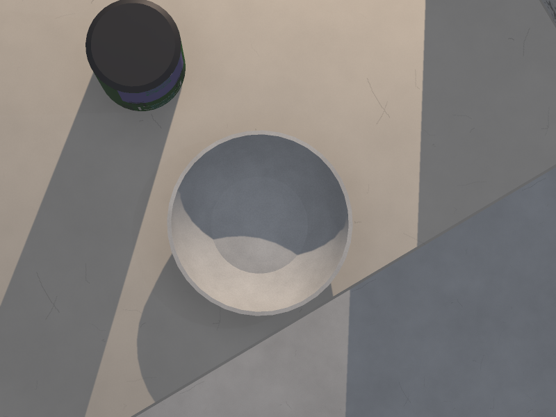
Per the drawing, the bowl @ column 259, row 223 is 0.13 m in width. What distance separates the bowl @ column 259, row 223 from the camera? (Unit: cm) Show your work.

Actual size = 13.0 cm, as given
Edges: (194, 157), (324, 287)
Apparent size = sqrt((324 - 194)^2 + (287 - 157)^2) = 184 px
Focal length ≈ 1840 px
Distance from the camera = focal length * actual size / apparent size = 1840 * 13.0 / 184 = 130.0 cm
